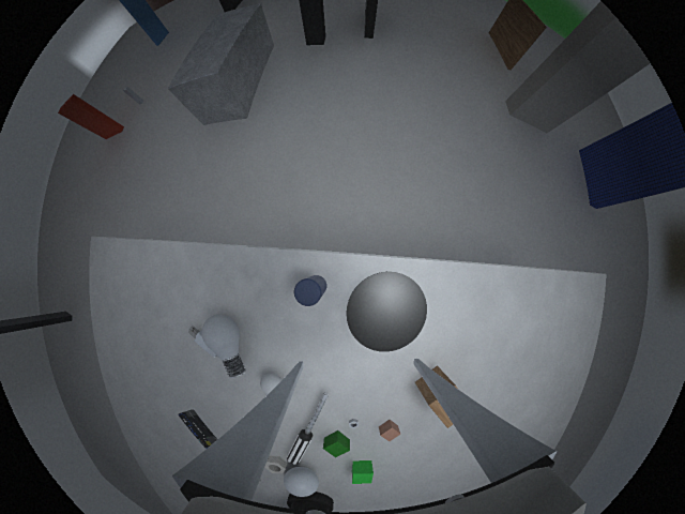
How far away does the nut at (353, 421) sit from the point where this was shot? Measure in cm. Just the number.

25.5

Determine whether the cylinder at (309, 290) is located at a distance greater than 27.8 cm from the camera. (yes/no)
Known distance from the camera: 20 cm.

No

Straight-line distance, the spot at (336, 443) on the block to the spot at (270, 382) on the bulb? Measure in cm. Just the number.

12.9

